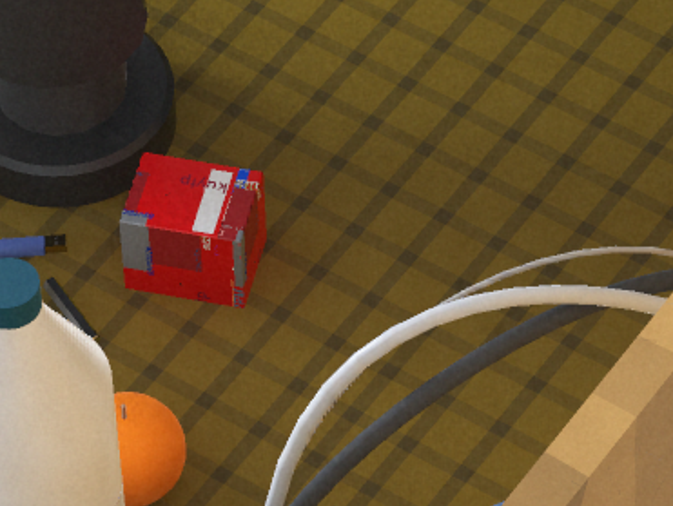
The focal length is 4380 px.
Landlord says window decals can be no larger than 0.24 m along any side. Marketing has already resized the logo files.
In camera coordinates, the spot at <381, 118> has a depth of 2.49 m.
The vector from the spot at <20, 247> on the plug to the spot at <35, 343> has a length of 0.4 m.
